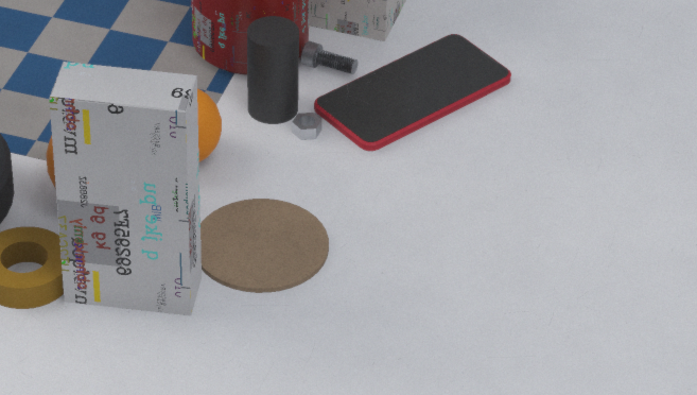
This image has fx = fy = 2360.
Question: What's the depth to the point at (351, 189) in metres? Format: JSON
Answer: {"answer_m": 1.69}

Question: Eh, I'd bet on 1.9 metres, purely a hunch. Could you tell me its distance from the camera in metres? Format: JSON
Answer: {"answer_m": 1.69}

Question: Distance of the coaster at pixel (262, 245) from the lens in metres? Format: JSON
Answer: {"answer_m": 1.64}

